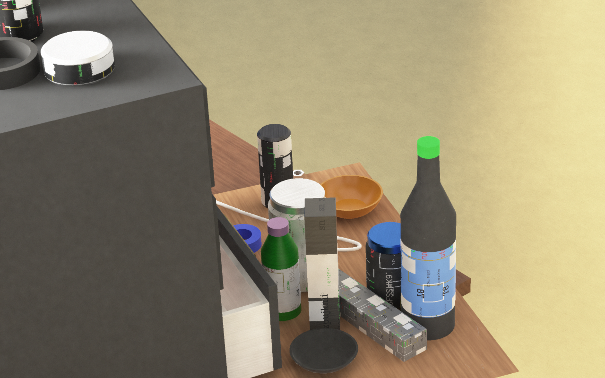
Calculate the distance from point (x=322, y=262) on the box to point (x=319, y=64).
7.9 feet.
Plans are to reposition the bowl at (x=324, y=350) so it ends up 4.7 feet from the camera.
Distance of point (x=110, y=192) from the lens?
6 feet.
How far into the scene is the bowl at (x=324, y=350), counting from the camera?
7 feet.
